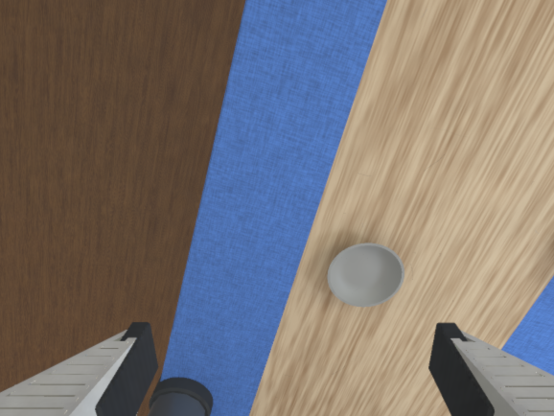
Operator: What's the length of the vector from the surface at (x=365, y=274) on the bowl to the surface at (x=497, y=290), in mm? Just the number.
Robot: 160
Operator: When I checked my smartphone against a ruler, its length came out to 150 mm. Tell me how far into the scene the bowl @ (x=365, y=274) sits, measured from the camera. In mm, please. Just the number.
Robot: 389
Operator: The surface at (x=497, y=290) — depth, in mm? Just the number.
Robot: 389
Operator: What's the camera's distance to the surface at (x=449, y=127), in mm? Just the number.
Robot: 321
